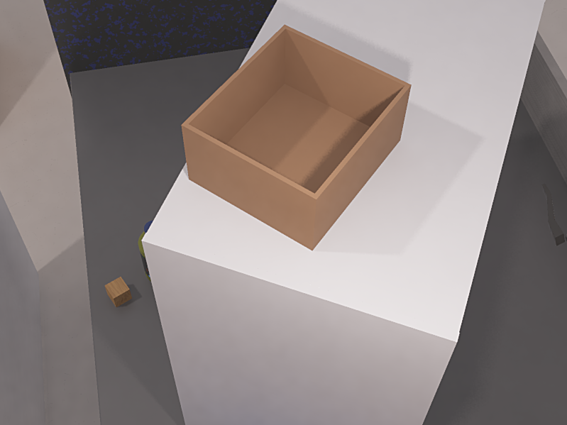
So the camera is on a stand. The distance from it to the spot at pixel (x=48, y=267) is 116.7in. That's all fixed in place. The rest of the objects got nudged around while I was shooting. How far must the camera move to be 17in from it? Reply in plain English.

Going by the figure you gave, it's 99.7in.

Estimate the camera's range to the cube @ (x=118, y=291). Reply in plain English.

The camera is 68.1in from the cube @ (x=118, y=291).

